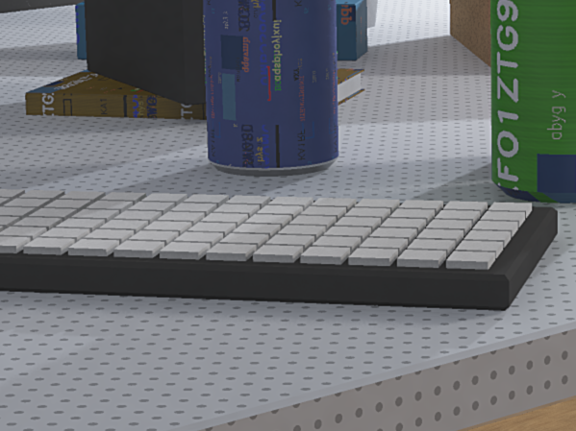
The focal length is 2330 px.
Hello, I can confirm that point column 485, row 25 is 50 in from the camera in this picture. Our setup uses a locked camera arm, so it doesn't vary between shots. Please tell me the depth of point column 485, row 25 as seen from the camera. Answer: 50 in
